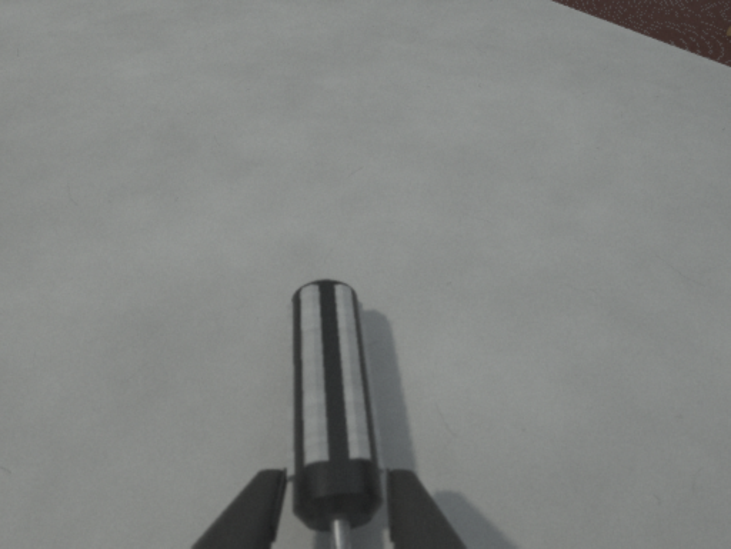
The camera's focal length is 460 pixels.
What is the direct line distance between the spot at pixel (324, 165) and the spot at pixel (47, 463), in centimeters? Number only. 14.6
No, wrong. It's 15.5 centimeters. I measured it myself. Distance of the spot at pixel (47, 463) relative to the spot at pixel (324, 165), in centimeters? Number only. 15.5
